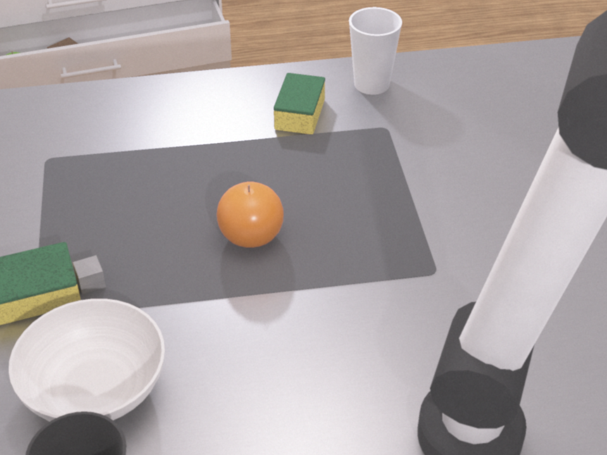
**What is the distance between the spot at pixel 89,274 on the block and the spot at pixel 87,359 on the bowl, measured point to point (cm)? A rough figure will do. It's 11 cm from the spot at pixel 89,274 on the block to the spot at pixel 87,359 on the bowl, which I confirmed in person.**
11 cm

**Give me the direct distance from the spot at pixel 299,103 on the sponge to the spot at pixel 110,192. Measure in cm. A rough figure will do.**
29 cm

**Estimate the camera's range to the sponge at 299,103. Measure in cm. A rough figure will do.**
138 cm

